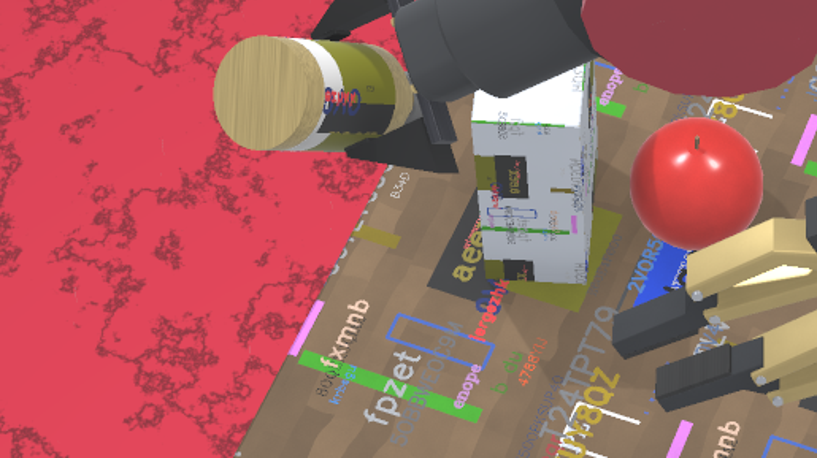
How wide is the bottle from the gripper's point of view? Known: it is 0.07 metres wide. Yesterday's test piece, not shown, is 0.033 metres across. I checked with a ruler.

0.07 metres

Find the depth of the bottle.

1.69 metres

